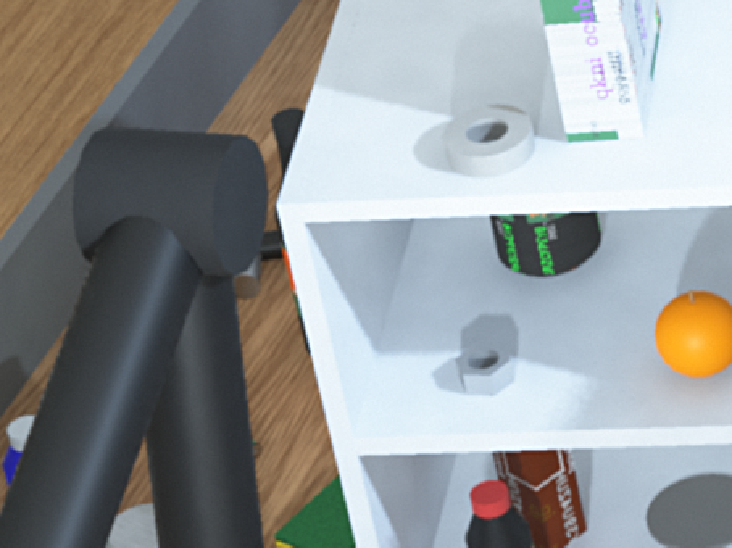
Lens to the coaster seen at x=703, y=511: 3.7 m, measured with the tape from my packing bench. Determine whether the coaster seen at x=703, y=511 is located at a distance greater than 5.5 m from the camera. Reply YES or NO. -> NO
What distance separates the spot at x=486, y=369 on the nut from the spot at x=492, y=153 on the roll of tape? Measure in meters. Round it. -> 0.2 m
